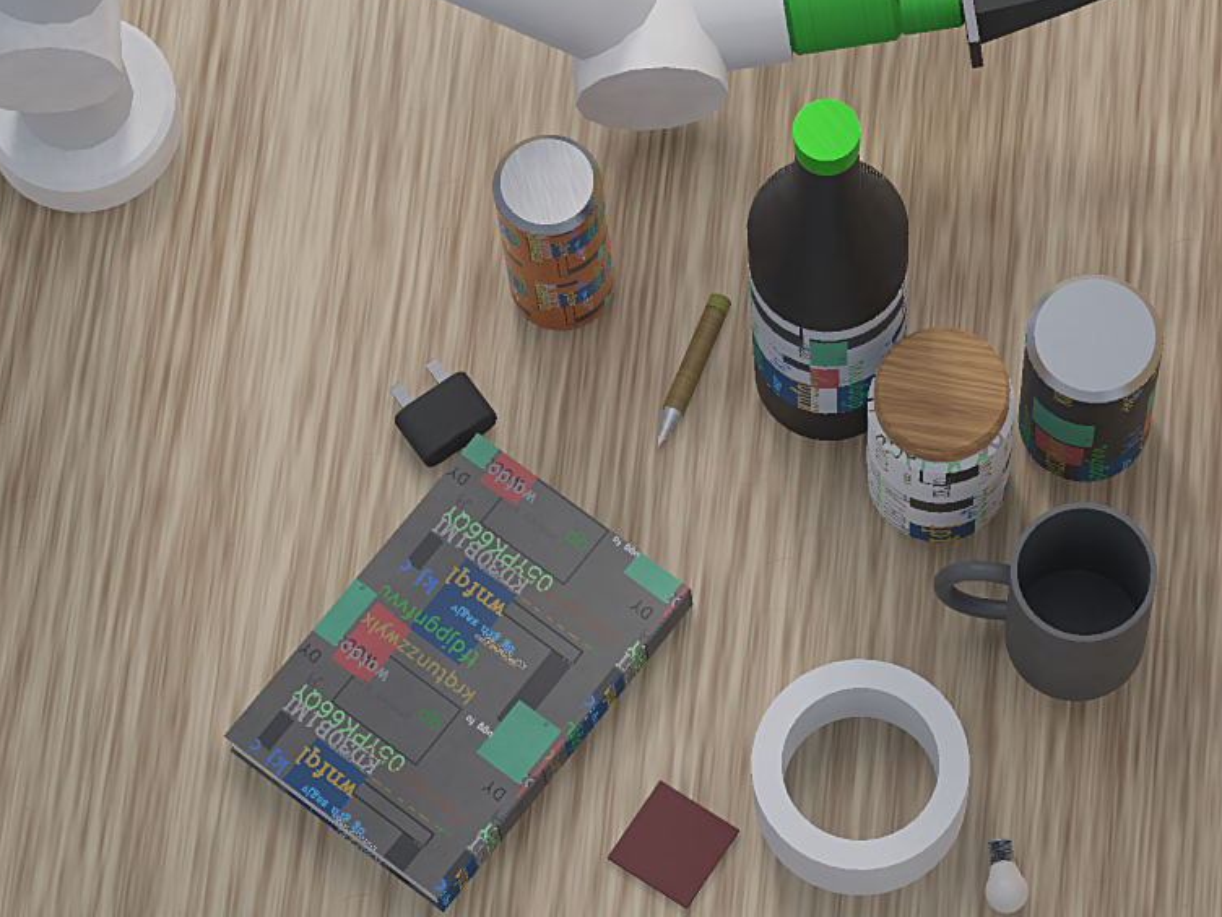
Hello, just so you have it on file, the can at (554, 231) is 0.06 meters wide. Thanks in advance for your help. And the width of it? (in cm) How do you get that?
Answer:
True span = 6.0 cm (as stated)
There's nothing to calculate: the width is 6.0 cm.
